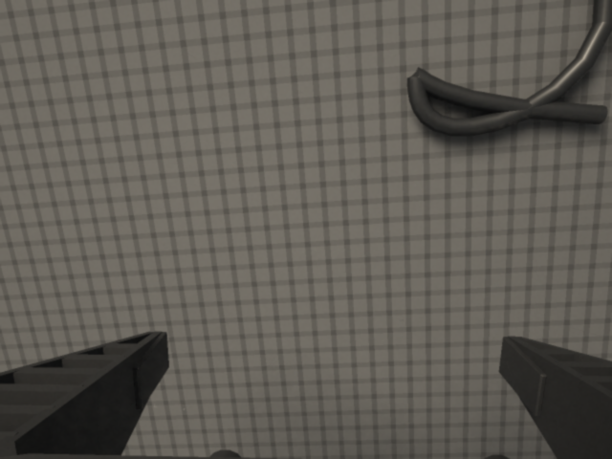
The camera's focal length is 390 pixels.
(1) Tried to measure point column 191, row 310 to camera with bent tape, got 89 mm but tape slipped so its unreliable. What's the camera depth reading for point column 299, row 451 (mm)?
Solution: 192
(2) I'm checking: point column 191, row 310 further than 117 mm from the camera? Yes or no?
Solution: yes
